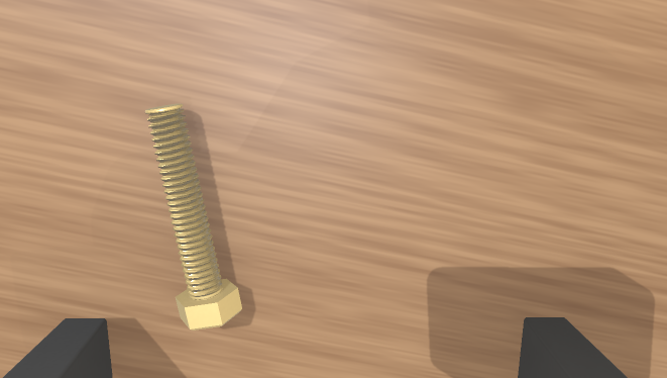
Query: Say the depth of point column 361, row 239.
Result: Estimated at 12.8 cm.
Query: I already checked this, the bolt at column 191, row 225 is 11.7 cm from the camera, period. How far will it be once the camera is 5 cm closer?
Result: That comes to 6.7 cm.
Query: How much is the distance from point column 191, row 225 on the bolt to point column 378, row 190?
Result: 4.2 cm
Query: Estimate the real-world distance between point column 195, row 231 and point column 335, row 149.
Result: It comes to 3.5 cm.
